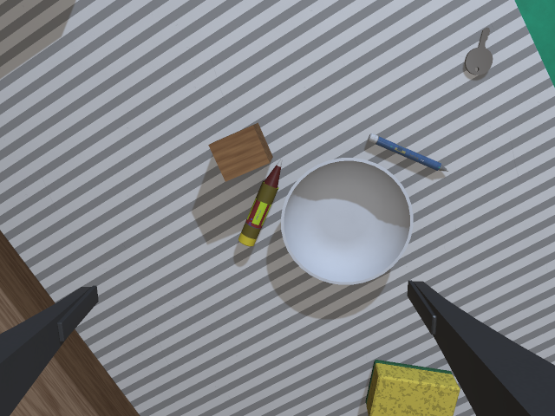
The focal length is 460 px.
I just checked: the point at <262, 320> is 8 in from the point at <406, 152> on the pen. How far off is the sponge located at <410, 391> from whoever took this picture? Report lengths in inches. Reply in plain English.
16.4 in.
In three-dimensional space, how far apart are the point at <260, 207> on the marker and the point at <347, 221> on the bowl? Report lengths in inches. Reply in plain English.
Straight line: 3.1 in.
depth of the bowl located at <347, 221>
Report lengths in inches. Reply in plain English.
The depth is 16.1 in.
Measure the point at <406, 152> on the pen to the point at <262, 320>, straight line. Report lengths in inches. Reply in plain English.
Straight line: 8 in.
